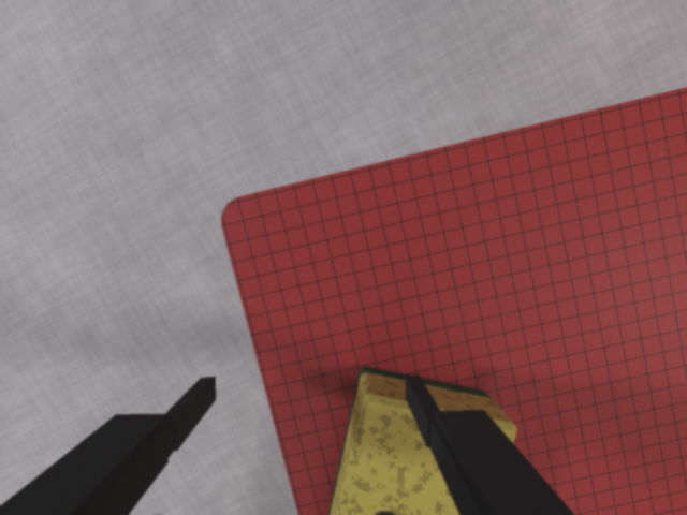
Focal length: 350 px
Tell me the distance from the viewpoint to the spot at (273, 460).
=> 6 in.
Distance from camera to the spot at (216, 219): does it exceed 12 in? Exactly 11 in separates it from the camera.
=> No.
